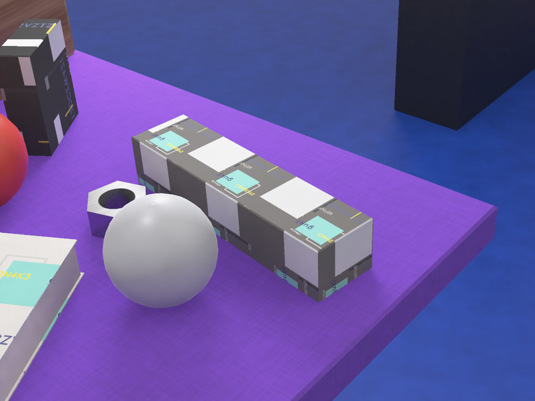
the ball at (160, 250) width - 0.064 metres
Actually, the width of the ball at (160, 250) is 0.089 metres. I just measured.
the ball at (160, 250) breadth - 0.089 metres
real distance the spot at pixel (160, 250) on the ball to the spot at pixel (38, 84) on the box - 0.313 metres
